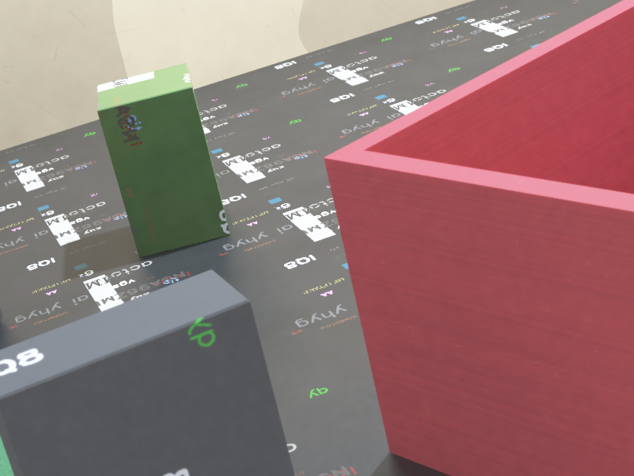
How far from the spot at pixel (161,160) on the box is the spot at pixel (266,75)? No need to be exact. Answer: roughly 17 inches
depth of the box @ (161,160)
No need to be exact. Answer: roughly 42 inches
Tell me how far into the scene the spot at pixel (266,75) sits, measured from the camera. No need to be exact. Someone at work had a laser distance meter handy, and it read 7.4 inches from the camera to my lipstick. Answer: roughly 58 inches
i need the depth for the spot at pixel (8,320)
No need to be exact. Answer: roughly 41 inches
